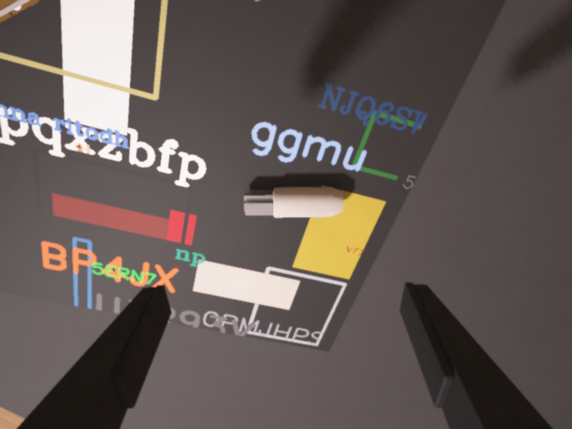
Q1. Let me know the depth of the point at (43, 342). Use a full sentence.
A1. The z-distance from the camera to the point at (43, 342) is 0.24m.

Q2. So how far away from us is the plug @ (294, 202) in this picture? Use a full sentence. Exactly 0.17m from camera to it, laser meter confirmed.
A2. The plug @ (294, 202) has a depth from the camera of 0.17m.

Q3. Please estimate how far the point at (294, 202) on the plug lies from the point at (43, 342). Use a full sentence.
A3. From the point at (294, 202) on the plug to the point at (43, 342) it is 0.207m.

